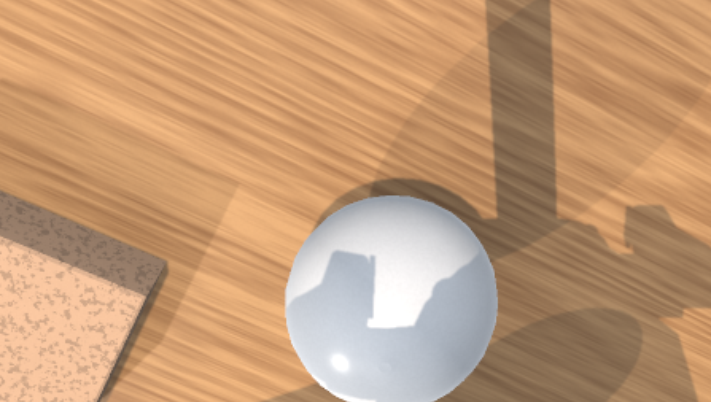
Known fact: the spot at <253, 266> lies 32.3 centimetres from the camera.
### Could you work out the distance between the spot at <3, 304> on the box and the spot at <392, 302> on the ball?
13.9 centimetres

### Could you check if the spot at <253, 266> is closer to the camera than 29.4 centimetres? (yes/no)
no

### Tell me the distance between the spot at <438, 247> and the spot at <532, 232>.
6.1 centimetres

